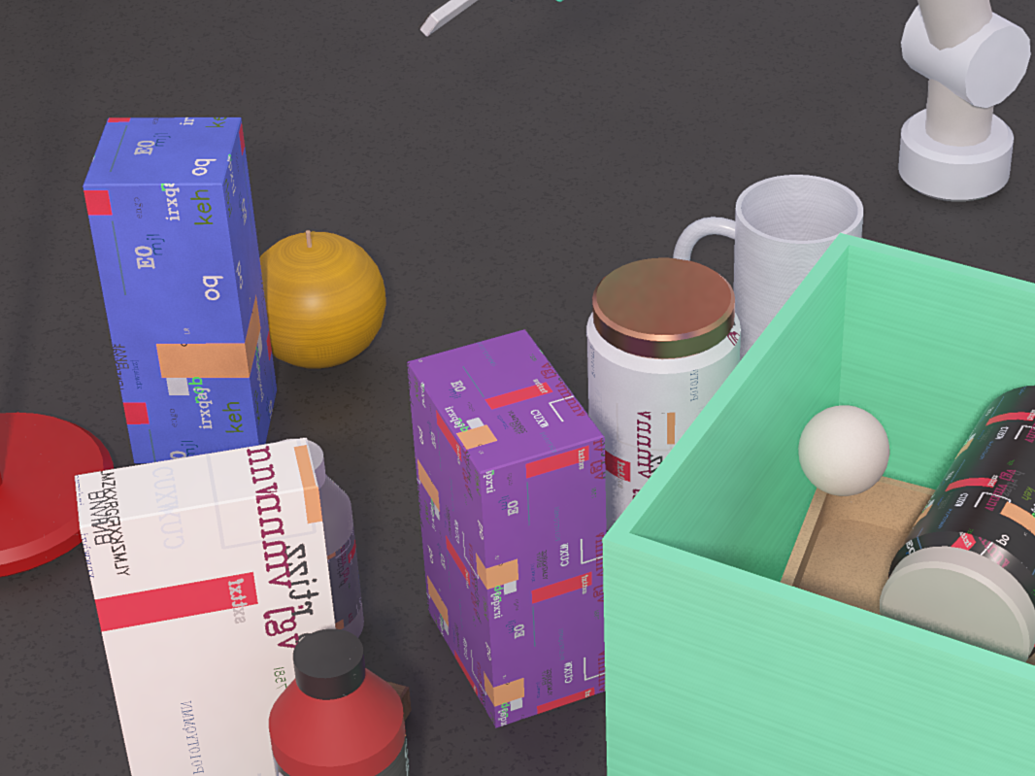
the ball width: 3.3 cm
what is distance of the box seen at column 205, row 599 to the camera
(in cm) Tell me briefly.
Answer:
The camera sees the box seen at column 205, row 599 at a depth of 75.6 cm.
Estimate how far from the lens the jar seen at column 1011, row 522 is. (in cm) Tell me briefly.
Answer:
The jar seen at column 1011, row 522 is at a depth of 75.1 cm.
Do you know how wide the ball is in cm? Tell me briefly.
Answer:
The ball has a width of 3.3 cm.
